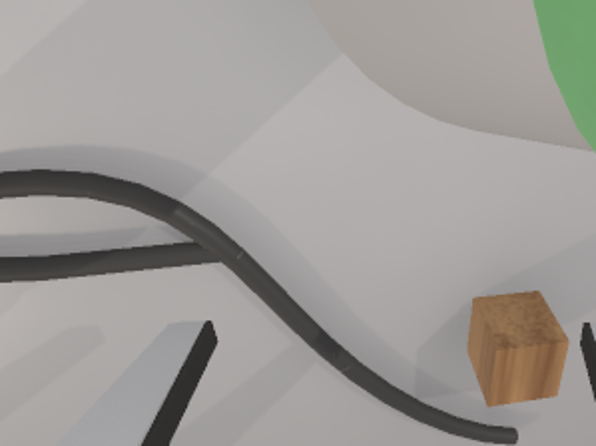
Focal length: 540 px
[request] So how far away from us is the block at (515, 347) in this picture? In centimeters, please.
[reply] 16.9 centimeters
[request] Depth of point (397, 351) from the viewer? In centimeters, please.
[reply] 20.4 centimeters
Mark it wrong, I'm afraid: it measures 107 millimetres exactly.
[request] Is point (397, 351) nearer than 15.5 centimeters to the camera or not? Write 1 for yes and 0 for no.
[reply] 1
